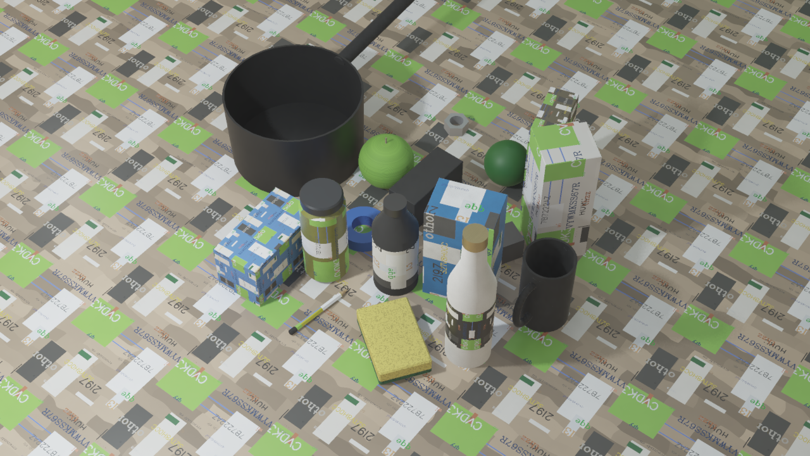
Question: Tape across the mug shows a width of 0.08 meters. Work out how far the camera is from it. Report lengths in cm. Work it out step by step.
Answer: True size: about 8.0 cm, as given
Edge pixels: (520, 280), (572, 289)
Size in the image = sqrt((572 - 520)^2 + (289 - 280)^2) = 53 px
Focal length: about 1220 px
Depth = focal length * true size / size in the image = 1220 * 8.0 / 53 = 184.2 cm
